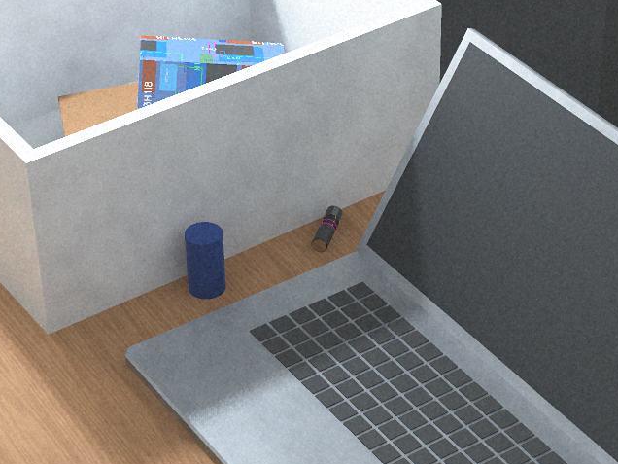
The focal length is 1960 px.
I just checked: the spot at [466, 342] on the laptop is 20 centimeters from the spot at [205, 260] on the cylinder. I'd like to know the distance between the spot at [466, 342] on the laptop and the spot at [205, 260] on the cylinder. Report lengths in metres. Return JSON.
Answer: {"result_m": 0.2}
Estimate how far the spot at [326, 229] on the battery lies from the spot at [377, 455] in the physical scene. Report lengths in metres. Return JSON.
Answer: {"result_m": 0.25}
